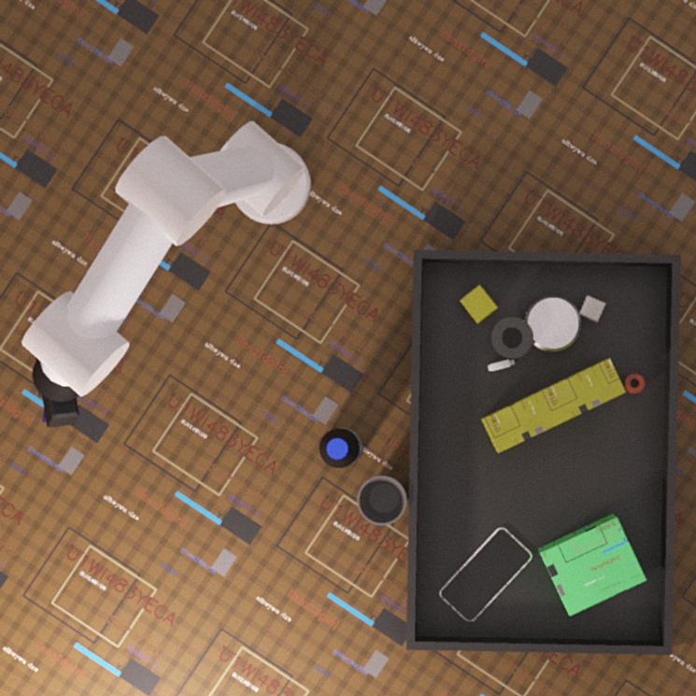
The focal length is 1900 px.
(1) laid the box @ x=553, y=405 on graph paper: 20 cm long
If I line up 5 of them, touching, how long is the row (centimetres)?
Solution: That comes to 100 cm.
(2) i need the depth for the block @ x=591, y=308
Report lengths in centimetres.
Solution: 285 cm from the camera.
